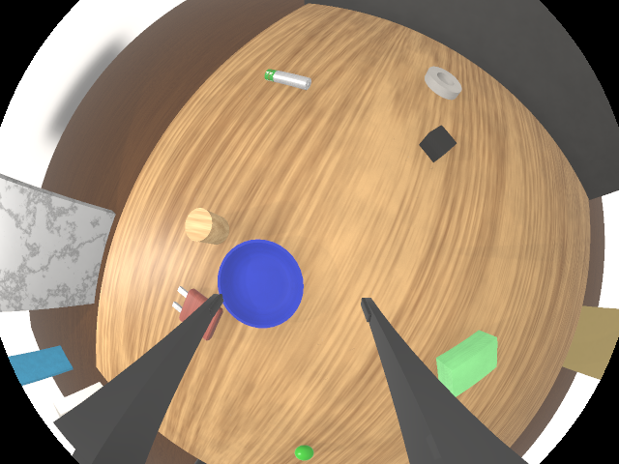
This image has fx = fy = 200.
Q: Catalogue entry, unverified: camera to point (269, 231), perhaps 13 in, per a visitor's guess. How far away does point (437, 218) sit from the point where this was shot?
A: About 7.8 in.
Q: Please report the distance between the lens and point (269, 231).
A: About 8 in.
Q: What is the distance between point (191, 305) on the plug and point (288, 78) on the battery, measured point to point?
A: About 11.8 in.
